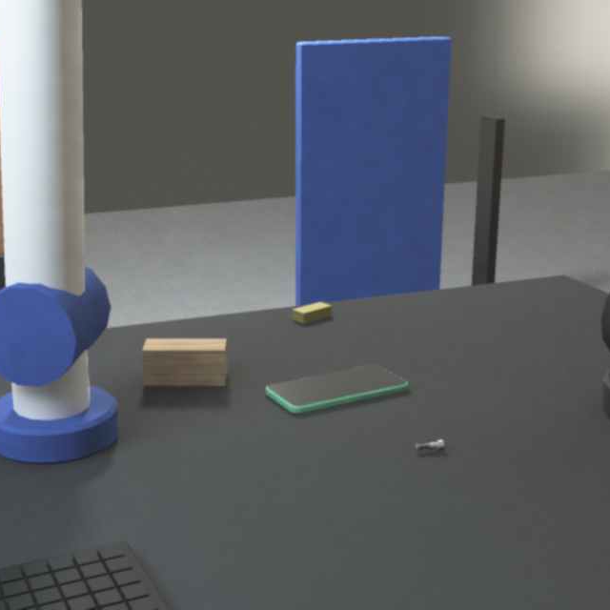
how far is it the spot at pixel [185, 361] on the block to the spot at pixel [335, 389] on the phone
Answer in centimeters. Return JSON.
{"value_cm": 16.6}
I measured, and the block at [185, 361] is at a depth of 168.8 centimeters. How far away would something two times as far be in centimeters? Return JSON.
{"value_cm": 337.6}
